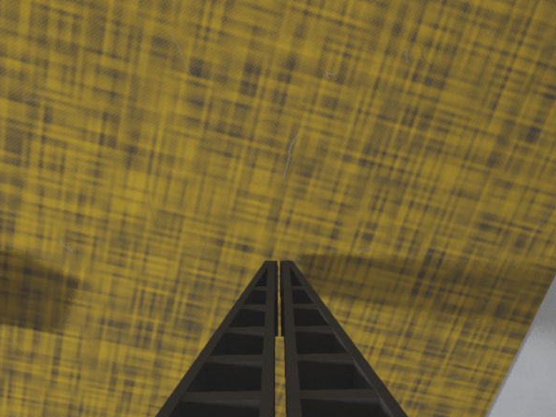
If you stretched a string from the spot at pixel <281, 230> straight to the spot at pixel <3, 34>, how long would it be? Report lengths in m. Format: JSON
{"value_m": 0.111}
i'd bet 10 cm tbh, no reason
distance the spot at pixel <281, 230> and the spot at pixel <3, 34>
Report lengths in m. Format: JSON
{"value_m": 0.111}
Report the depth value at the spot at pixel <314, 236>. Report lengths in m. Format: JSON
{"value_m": 0.156}
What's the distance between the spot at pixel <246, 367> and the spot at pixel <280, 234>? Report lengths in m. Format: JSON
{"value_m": 0.071}
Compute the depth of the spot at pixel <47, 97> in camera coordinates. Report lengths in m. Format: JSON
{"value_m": 0.139}
